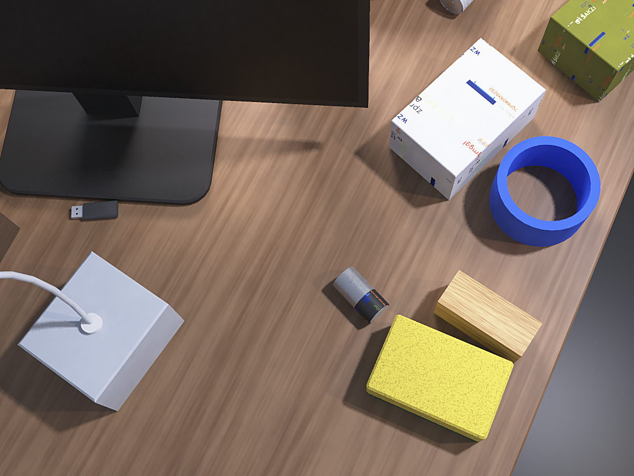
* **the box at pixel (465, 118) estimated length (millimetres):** 136
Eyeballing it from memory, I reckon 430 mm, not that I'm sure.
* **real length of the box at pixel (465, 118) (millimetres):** 136
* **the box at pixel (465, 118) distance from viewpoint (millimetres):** 740
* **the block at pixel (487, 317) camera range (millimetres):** 696
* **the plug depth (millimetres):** 786
